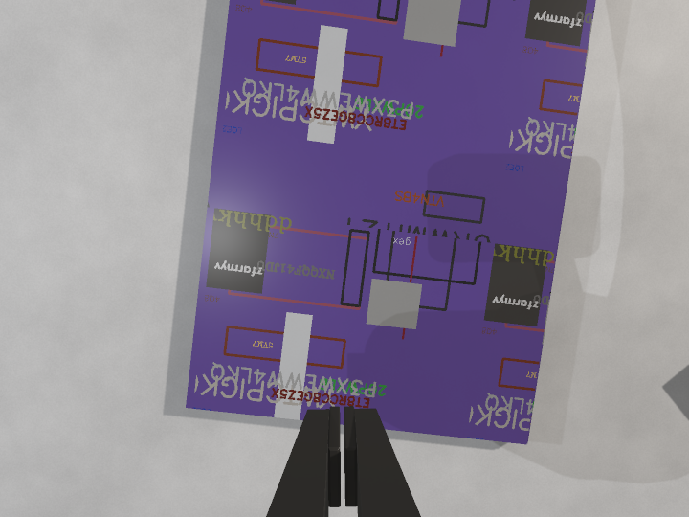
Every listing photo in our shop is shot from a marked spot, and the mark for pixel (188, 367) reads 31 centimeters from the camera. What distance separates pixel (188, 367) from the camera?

31 centimeters.

